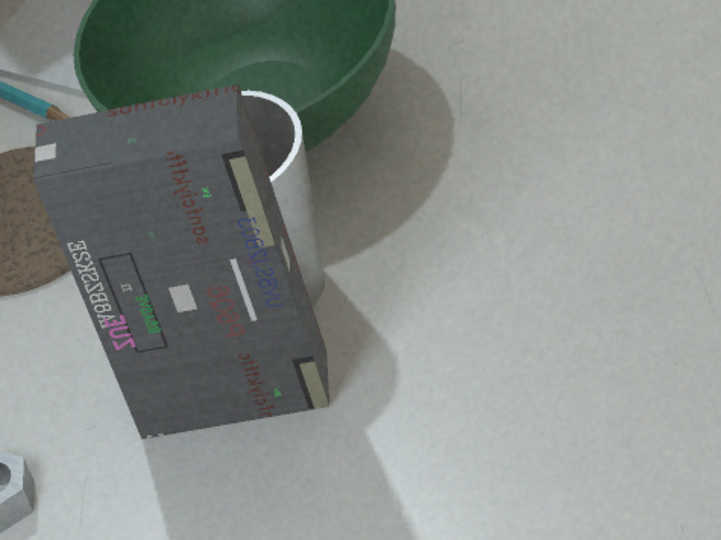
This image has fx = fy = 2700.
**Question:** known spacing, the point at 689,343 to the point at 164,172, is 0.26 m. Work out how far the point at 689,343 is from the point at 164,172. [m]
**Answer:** 0.26 m

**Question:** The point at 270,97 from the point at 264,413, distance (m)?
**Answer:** roughly 0.147 m

